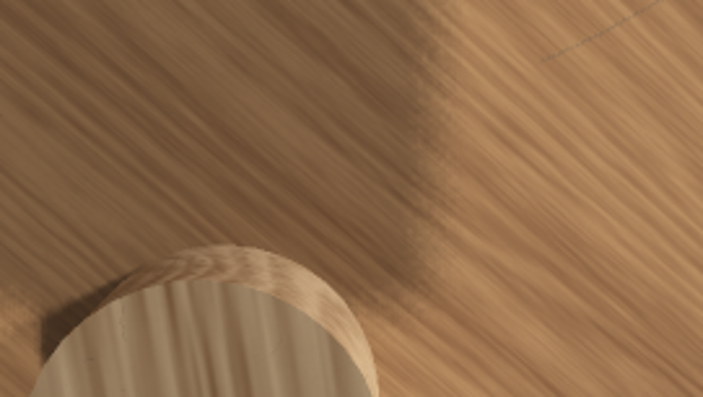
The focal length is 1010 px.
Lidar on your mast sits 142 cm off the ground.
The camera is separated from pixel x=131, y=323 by 15 cm.
